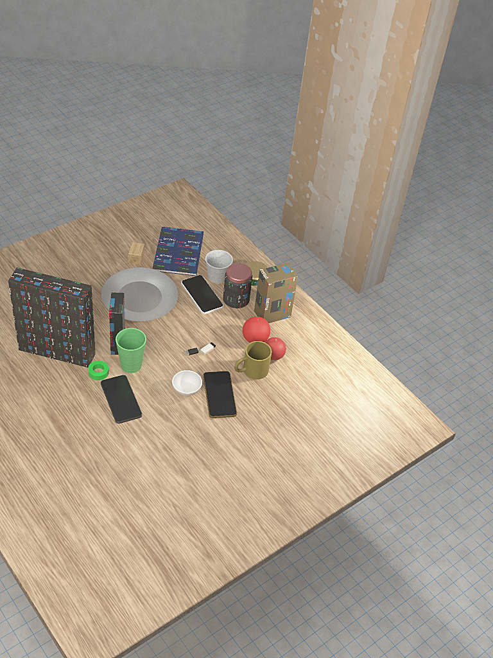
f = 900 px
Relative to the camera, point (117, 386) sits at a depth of 8.2 ft.
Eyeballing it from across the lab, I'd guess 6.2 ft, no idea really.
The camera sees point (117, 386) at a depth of 8.2 ft.
